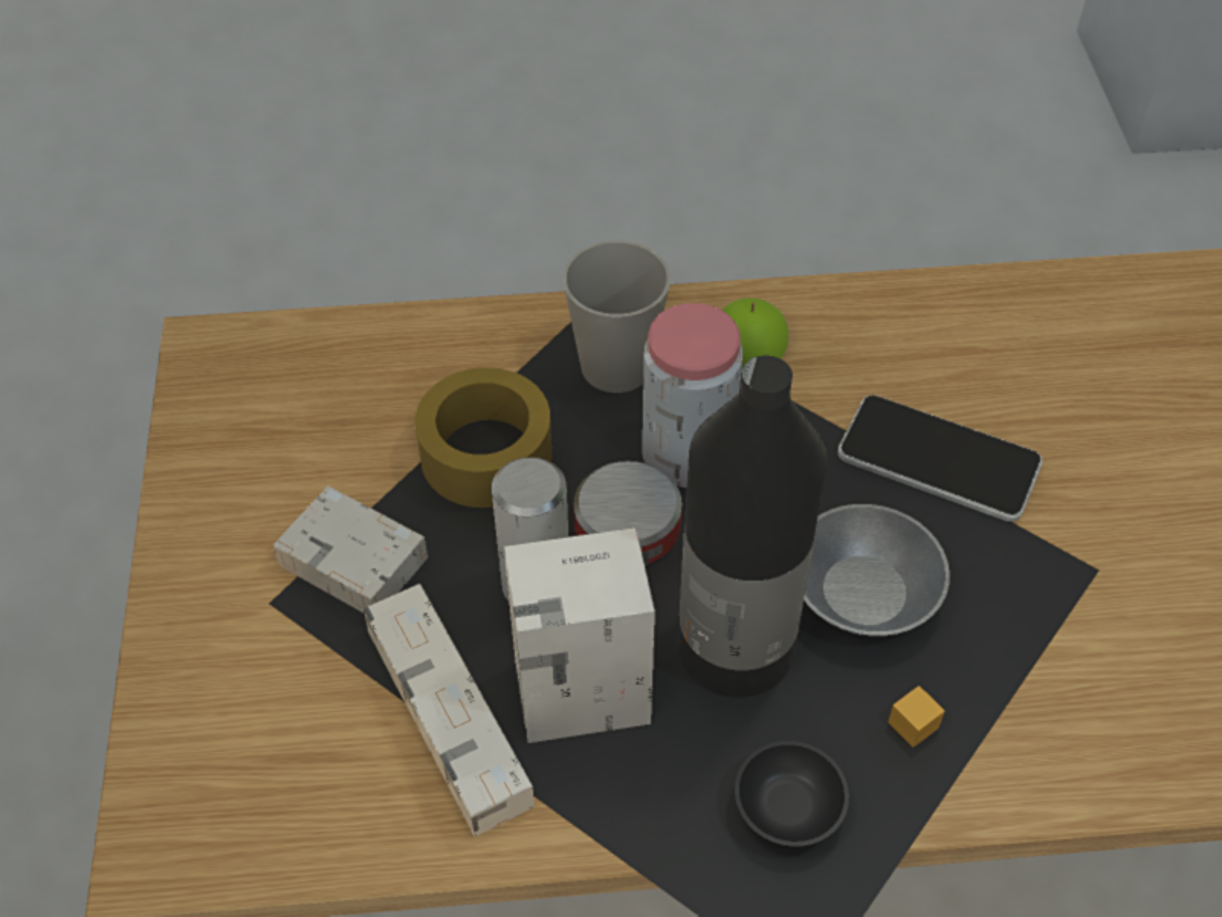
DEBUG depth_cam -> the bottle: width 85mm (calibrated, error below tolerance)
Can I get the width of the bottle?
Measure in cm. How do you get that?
Actual size = 8.5 cm (your figure)
Answer: 8.5 cm
